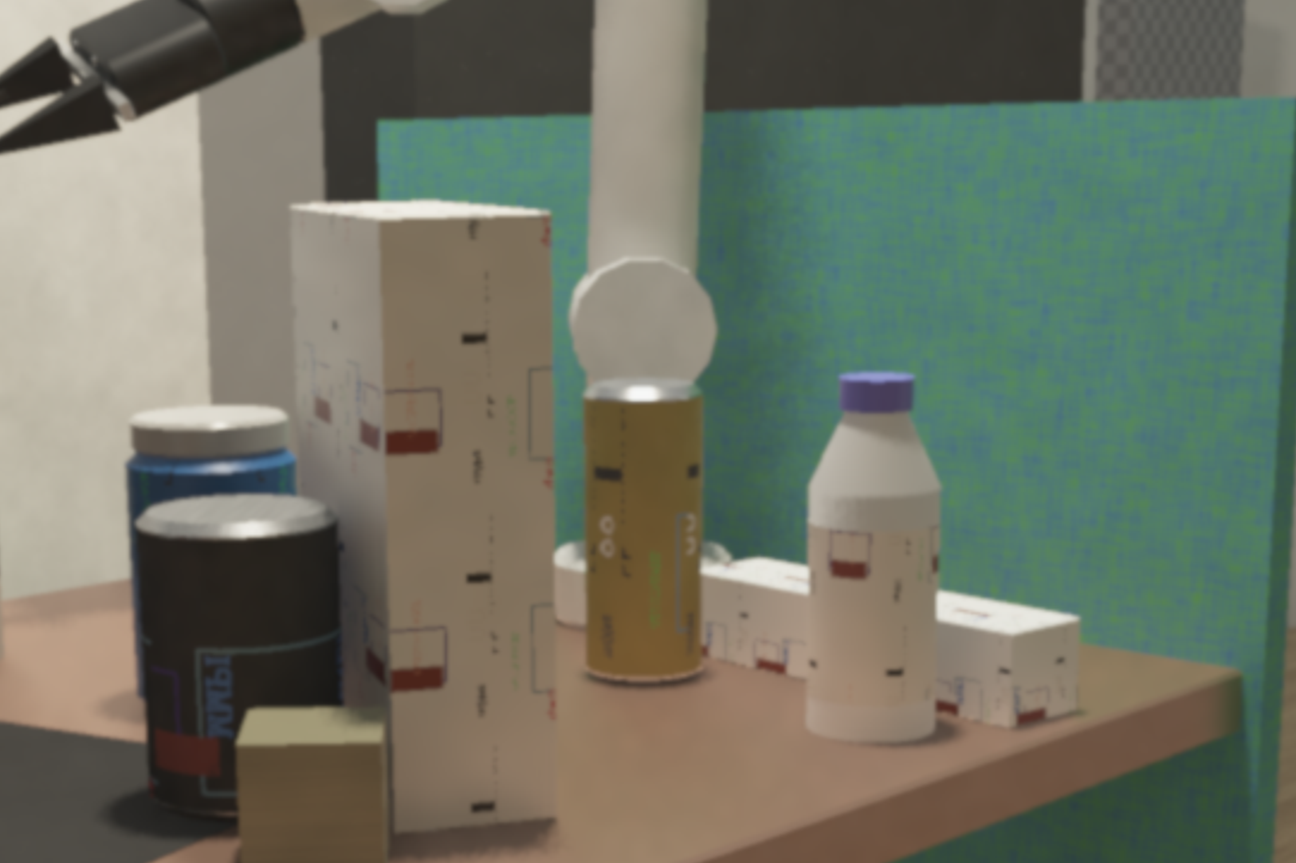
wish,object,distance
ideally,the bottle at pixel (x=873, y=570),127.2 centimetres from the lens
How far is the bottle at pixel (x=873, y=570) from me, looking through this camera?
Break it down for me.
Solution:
Actual size ≈ 5.1 cm
Endpoints: (808, 557), (937, 559)
Size in the image = sqrt((937 - 808)^2 + (559 - 557)^2) = 129 px
Focal length ≈ 2270 px
Depth = focal length * actual size / size in the image = 2270 * 5.1 / 129 = 89.7 cm
